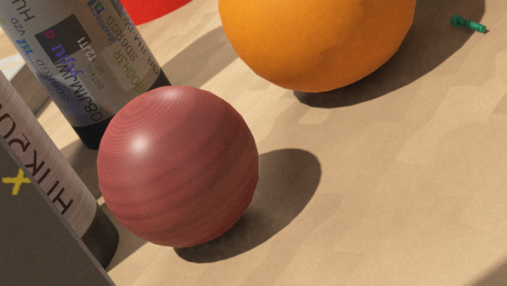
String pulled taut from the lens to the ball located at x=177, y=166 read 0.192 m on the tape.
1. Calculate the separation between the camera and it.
0.192 m, going by the figure you gave.
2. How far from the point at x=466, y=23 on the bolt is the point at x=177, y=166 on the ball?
0.101 m
